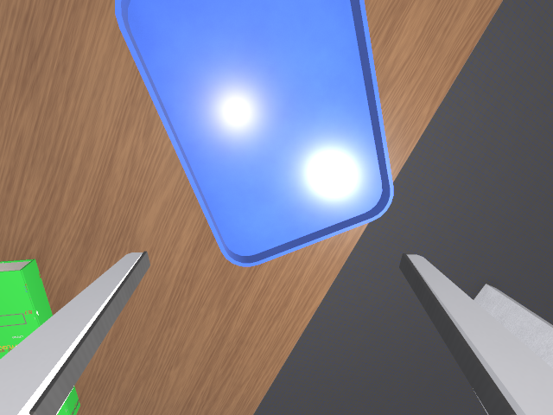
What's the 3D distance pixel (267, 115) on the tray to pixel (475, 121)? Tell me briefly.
From pixel (267, 115) on the tray to pixel (475, 121) it is 111.3 centimetres.
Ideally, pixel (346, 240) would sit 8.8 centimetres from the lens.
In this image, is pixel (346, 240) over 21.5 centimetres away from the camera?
Yes.
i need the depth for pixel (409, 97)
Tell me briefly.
The z-distance from the camera to pixel (409, 97) is 34.5 centimetres.
